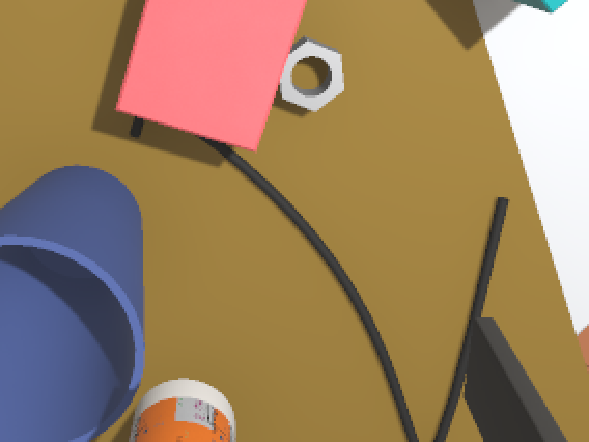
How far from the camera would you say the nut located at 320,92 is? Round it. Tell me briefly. Around 33 cm.
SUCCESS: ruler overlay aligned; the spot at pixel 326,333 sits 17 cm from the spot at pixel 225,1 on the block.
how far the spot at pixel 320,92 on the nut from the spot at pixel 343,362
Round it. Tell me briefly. 13 cm
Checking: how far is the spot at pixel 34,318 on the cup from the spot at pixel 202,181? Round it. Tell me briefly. 9 cm
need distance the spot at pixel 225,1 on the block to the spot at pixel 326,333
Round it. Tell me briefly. 17 cm
